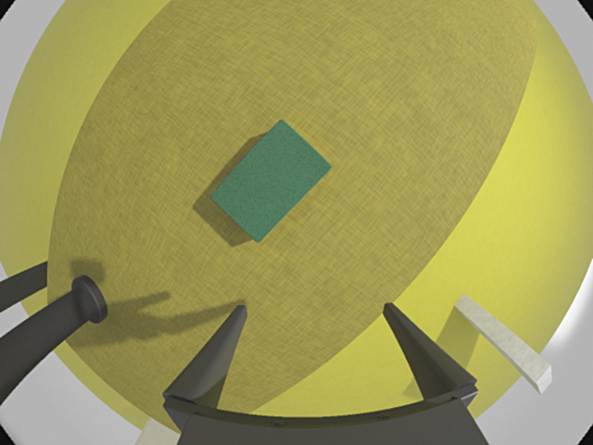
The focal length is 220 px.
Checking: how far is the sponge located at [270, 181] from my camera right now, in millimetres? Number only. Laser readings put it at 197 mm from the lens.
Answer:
197
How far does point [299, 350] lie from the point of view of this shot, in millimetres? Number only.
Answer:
264
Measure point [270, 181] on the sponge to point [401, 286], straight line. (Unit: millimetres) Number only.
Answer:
197
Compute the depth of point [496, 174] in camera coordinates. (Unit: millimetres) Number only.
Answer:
1090
